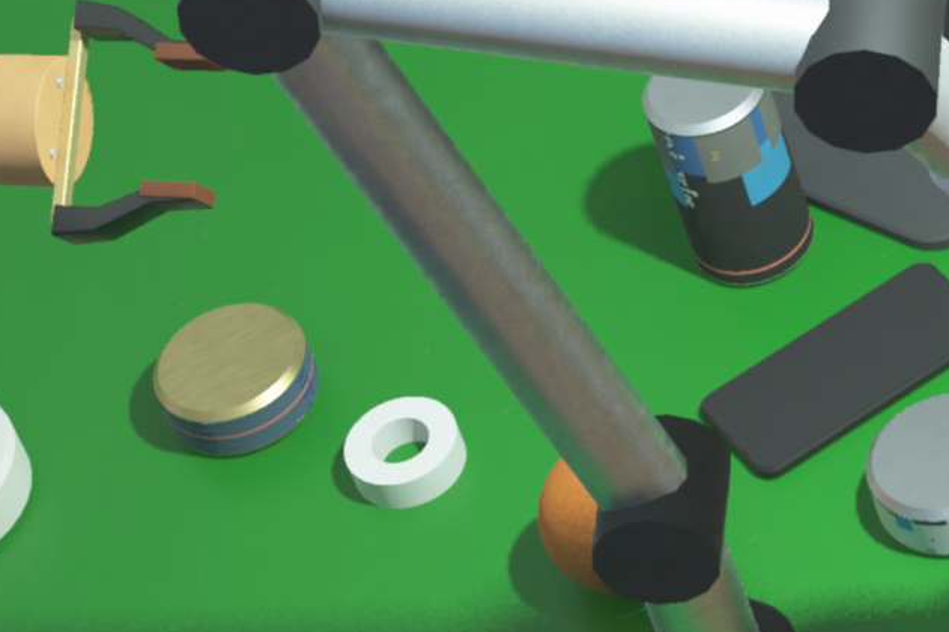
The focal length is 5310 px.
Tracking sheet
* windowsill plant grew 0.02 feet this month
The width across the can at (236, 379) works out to 0.3 feet.
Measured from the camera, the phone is 9 feet away.
